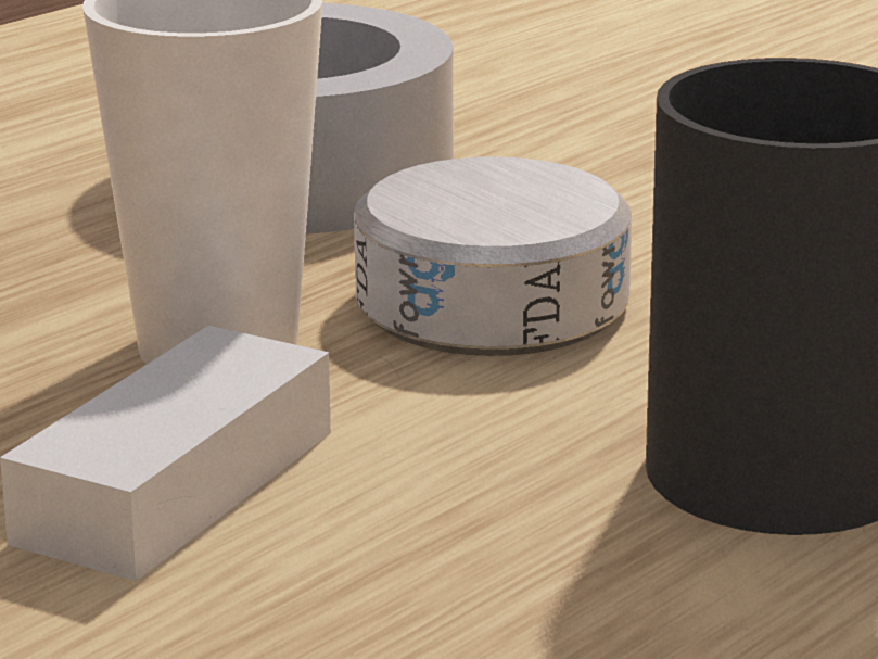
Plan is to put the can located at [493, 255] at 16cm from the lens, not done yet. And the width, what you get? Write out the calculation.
Depth ≈ 70.6 cm
Edge pixels: (355, 256), (630, 256)
Size in pixels = 630 − 355 = 275 px
Focal length ≈ 2350 px
Physical size = depth × size in pixels ÷ focal length = 70.6 × 275 ÷ 2350 = 8.3 cm
